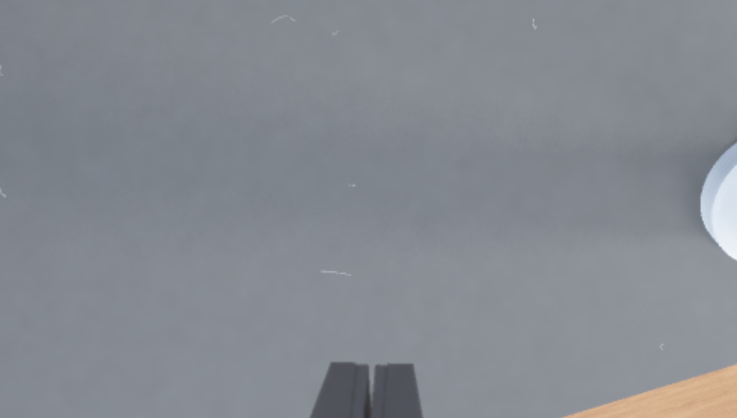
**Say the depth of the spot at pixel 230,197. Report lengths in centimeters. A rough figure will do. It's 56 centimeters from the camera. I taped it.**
It's 56 centimeters away.

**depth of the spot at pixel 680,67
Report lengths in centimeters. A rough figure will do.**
That's 53 centimeters.

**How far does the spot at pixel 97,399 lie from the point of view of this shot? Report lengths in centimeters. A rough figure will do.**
The depth is 64 centimeters.

